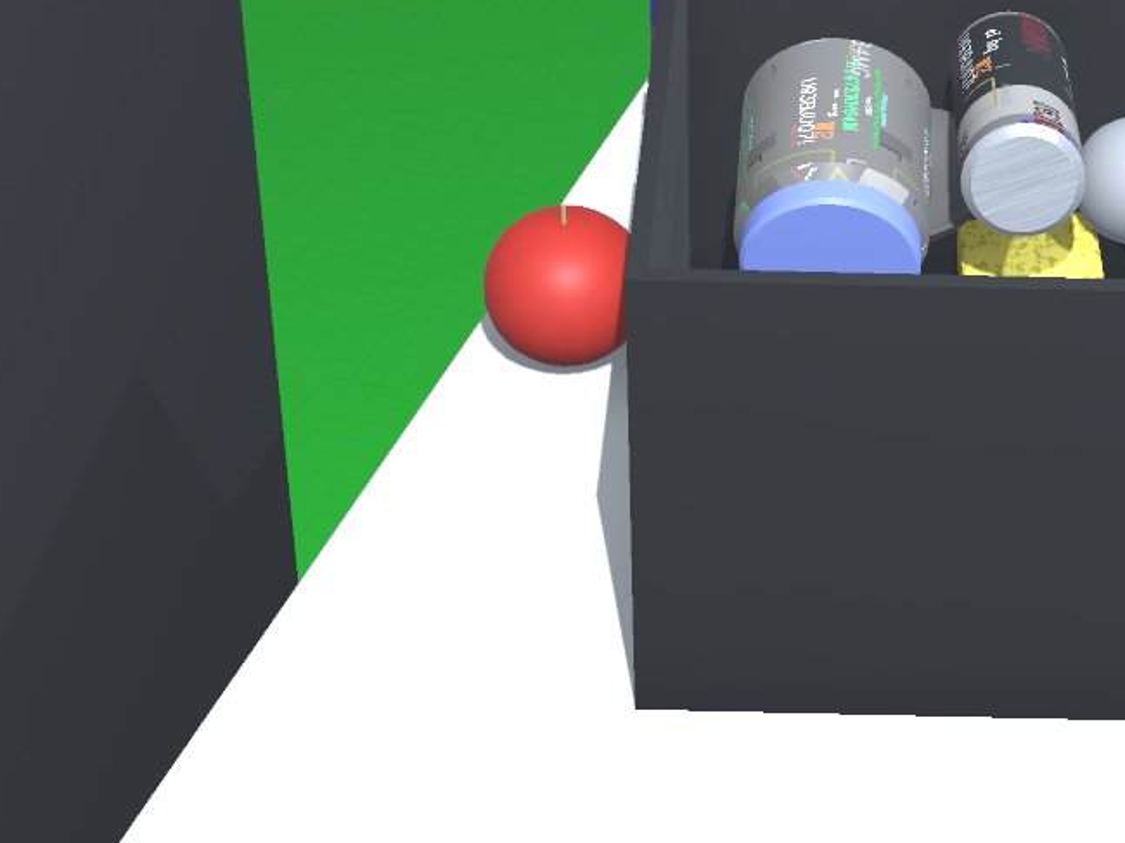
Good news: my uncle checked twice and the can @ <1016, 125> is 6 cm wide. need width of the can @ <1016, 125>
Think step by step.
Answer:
Physical size ≈ 6.0 cm (given)
So the width is 6.0 cm.
